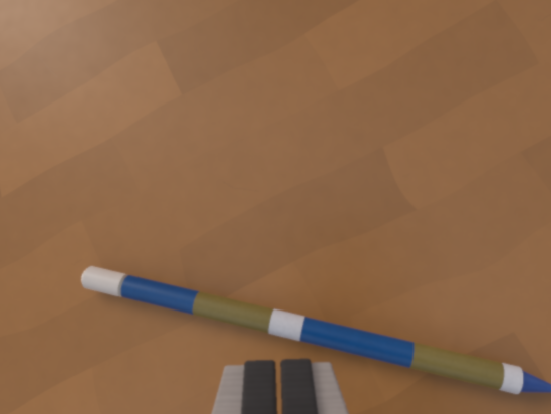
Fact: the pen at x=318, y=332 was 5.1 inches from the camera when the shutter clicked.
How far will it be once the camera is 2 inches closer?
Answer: 3.1 inches
